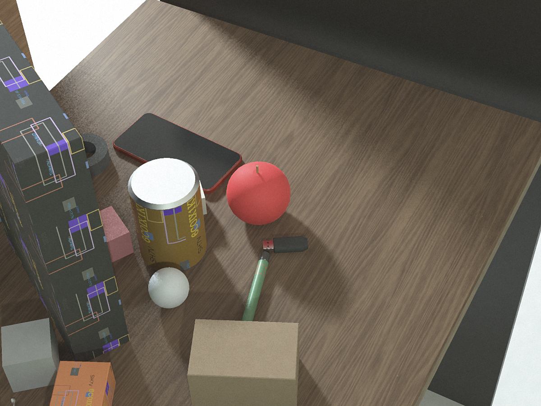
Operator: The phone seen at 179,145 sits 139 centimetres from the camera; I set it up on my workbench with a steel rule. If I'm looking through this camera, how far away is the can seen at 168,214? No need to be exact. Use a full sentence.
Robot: Measured from the camera, the can seen at 168,214 is 115 centimetres away.
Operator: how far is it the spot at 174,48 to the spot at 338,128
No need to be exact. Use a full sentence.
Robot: Measured point to point, the spot at 174,48 and the spot at 338,128 are 33 centimetres apart.
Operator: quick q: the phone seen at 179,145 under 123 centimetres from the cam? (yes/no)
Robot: no
